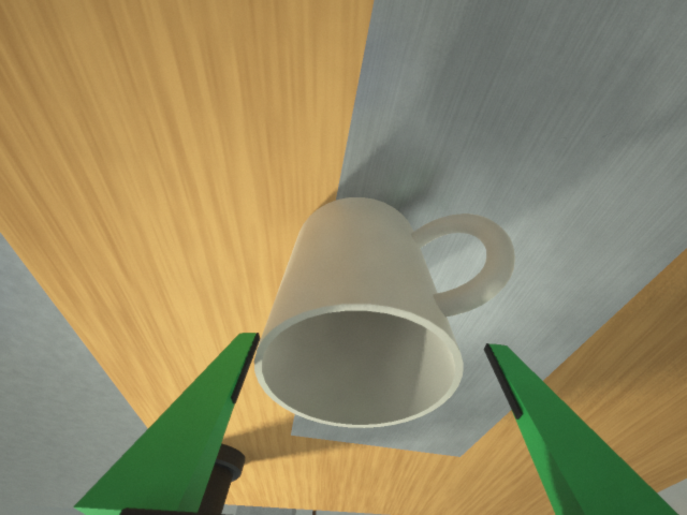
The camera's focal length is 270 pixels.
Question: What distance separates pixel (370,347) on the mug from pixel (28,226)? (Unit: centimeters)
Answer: ~24.6 cm

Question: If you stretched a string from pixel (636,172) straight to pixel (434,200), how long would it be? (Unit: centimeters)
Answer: Just about 10.9 cm.

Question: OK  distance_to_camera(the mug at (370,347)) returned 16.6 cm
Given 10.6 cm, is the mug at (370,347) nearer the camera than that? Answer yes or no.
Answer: no

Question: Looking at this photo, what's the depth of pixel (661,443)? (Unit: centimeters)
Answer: That's 32.1 cm.

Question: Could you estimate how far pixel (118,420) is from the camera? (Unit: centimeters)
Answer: 195.9 cm from the camera.

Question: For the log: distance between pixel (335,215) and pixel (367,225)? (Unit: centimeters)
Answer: It comes to 2.3 cm.

